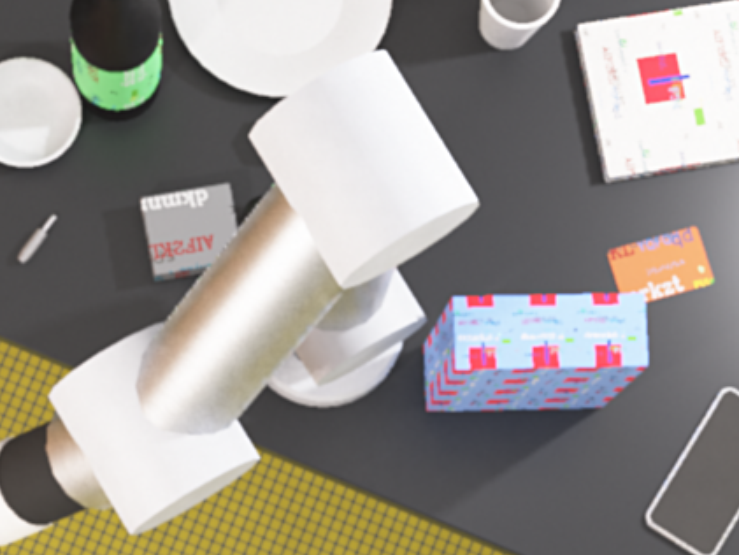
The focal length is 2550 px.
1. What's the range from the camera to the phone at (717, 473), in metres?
2.27
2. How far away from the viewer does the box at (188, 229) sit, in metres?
2.25
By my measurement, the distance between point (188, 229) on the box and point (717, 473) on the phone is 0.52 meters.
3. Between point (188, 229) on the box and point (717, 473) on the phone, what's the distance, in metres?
0.52
